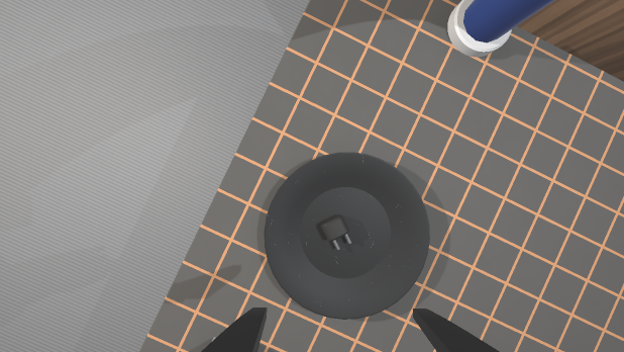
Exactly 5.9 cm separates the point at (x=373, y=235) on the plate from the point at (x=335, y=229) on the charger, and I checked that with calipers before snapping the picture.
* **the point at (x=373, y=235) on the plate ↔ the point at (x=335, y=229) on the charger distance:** 5.9 cm
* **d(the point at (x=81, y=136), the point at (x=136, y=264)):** 60.1 cm
